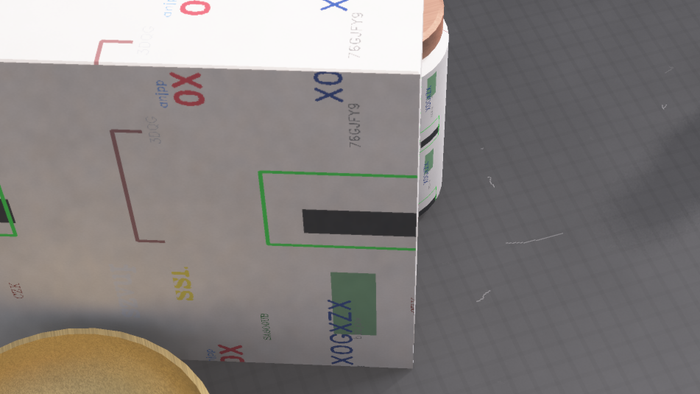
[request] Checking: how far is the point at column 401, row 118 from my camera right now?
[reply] The depth is 487 mm.
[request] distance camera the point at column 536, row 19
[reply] Close to 763 mm.
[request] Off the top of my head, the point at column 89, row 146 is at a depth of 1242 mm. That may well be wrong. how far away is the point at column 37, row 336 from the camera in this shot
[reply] The depth is 587 mm.
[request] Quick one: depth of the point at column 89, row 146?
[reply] Close to 510 mm.
